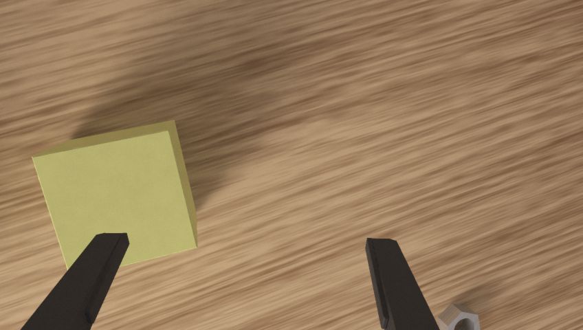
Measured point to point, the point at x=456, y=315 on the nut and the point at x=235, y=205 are 13.8 centimeters apart.
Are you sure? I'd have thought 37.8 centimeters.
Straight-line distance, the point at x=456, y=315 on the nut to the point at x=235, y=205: 13.8 centimeters.
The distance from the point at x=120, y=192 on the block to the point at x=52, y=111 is 6.2 centimeters.
